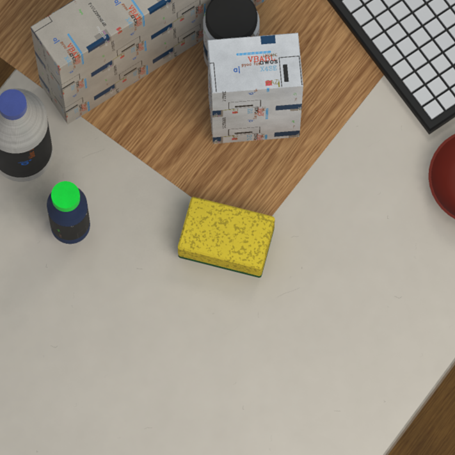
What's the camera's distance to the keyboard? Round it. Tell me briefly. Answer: Along the camera's viewing axis, the keyboard is 344 cm out.
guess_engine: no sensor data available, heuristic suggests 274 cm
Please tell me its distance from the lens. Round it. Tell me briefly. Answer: Relative to the camera, the keyboard sits at a depth of 344 cm.
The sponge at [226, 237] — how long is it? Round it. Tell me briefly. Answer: The longest visible dimension of the sponge at [226, 237] is 10 cm.
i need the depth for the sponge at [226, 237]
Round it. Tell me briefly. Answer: Along the camera's viewing axis, the sponge at [226, 237] is 335 cm out.
